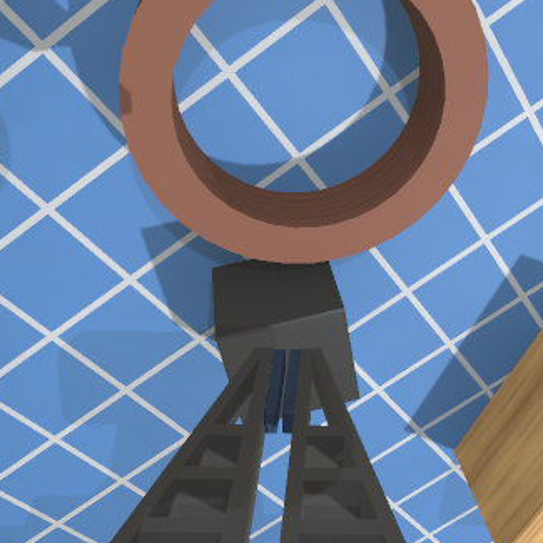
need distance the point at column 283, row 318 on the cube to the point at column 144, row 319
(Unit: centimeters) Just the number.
6.4
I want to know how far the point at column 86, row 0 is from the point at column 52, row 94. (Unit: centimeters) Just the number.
2.9
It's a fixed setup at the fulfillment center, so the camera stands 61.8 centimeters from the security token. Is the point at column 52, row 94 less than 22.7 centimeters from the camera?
yes
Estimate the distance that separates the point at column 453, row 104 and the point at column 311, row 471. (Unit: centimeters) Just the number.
11.8
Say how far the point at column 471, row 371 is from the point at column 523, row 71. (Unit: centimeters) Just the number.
13.2
